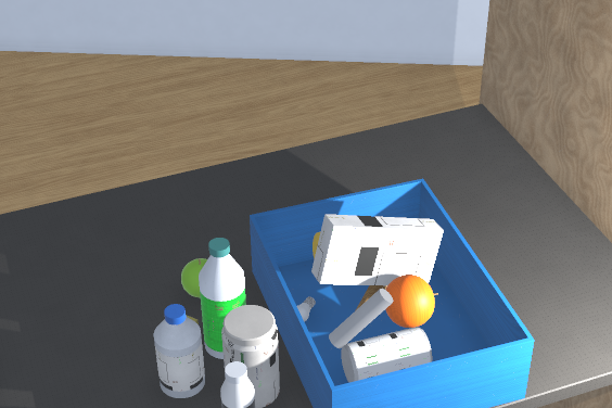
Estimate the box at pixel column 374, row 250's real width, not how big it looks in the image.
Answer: 0.1 meters
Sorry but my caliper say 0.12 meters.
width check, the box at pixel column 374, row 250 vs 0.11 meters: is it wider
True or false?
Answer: true
